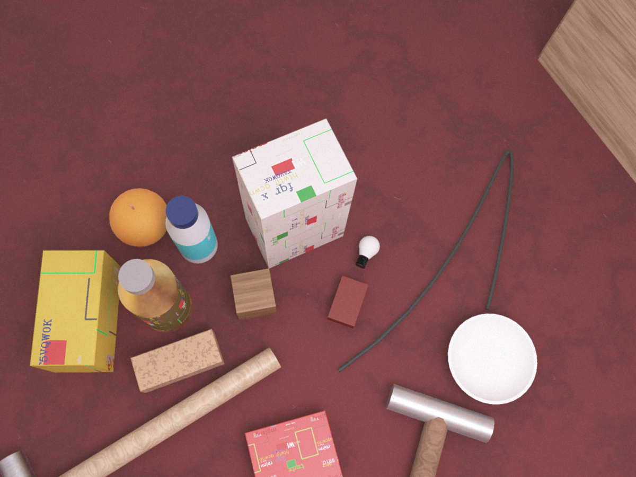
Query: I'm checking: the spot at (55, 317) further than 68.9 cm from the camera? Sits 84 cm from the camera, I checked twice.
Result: Yes
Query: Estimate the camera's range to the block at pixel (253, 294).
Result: Roughly 89.7 cm
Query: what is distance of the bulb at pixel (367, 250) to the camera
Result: Roughly 94.9 cm
